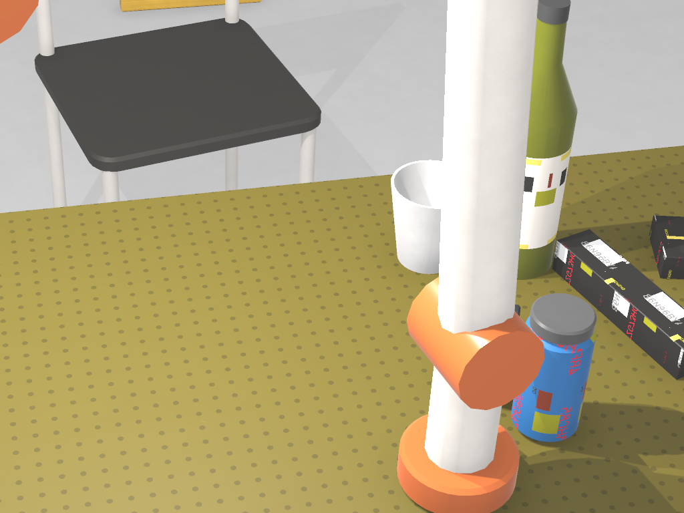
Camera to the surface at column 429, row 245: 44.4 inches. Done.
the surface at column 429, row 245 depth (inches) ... 44.4
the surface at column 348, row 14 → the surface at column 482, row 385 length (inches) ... 87.2
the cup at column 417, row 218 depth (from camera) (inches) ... 43.7
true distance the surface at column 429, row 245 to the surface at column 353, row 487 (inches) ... 9.4
